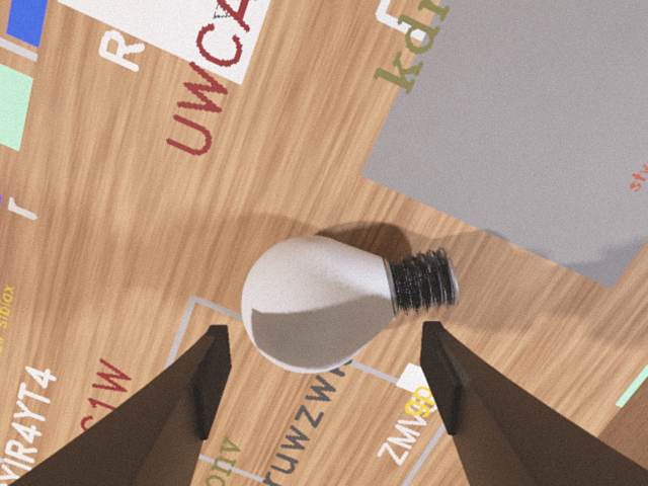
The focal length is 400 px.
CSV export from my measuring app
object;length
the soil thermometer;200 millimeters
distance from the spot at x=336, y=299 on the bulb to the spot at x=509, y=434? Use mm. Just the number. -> 72
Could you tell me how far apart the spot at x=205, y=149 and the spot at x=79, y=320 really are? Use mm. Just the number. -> 116
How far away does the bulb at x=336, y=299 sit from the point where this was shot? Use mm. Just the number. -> 142
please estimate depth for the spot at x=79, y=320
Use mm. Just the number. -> 209
